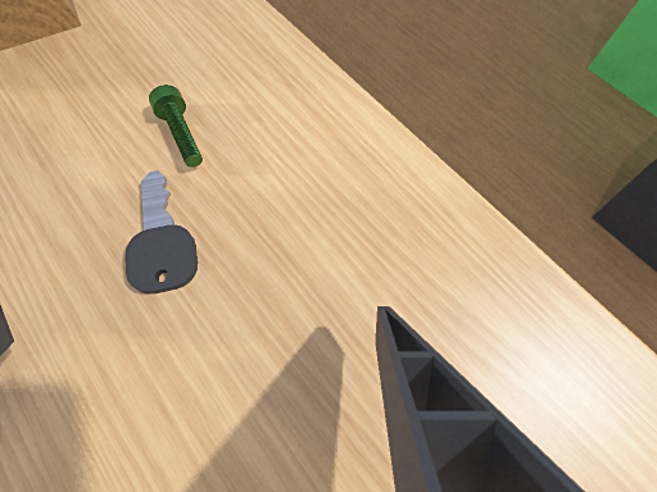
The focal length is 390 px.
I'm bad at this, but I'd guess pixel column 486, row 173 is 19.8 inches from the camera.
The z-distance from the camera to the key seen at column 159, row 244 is 4.8 inches.
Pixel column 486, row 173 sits 46.6 inches from the camera.
